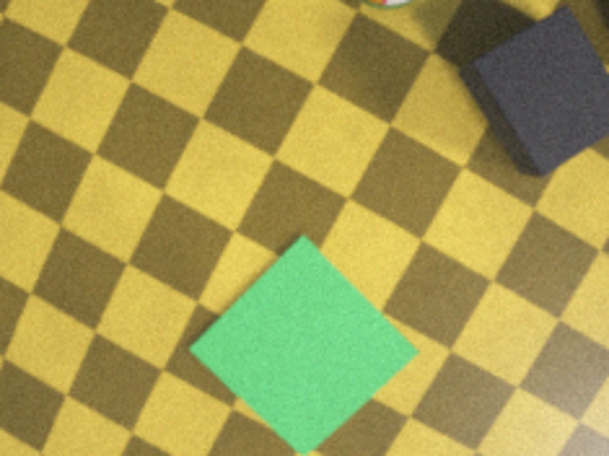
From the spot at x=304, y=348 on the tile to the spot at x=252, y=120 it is 126 mm.
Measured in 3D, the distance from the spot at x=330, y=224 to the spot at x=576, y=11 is 178 mm.
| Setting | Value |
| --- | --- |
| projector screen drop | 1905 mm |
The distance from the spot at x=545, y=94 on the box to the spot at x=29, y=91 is 276 mm.
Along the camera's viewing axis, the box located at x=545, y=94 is 334 mm out.
